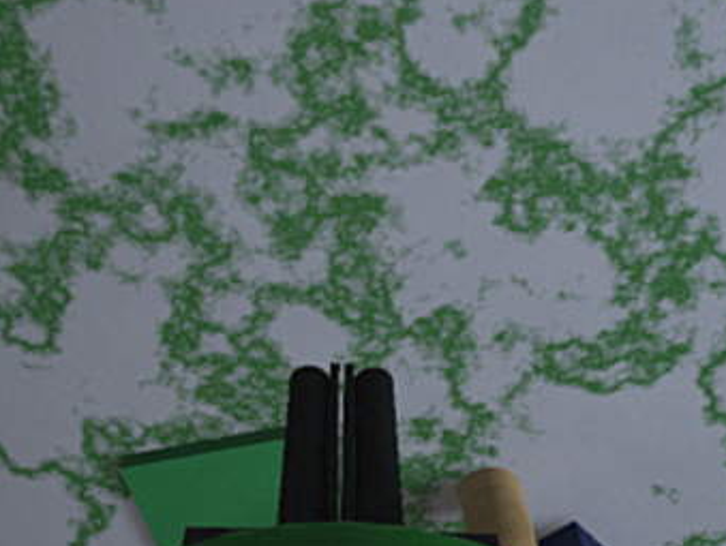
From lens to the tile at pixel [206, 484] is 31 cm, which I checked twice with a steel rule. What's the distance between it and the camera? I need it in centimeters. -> 31 cm
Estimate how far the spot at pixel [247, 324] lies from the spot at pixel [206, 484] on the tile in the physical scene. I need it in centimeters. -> 6.8 cm
